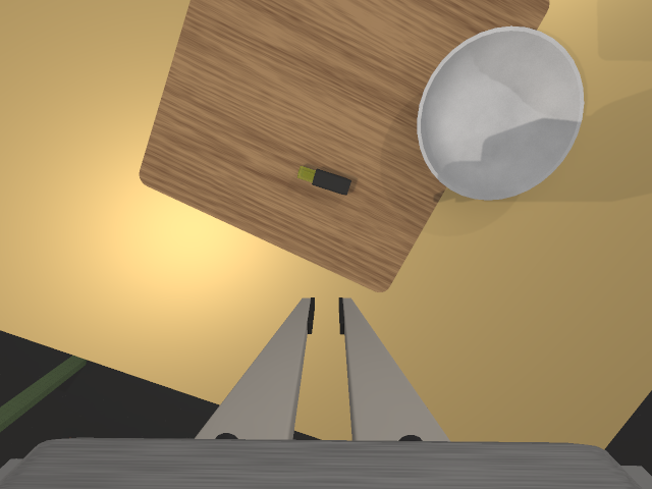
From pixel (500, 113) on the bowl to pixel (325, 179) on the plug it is 0.165 m.
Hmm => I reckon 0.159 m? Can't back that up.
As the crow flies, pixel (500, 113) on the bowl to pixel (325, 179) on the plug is 0.165 m.
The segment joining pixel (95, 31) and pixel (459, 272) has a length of 0.407 m.
